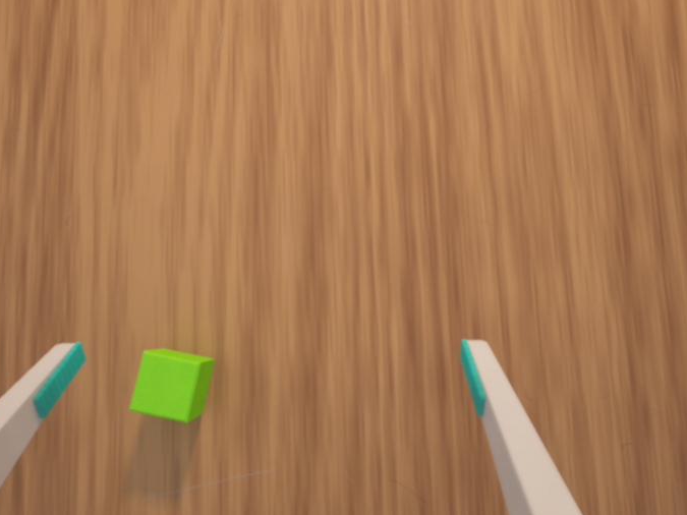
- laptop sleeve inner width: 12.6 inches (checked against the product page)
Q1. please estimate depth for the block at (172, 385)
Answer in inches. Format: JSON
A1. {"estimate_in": 6.7}

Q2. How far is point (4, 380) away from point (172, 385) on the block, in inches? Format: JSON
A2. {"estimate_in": 2.8}

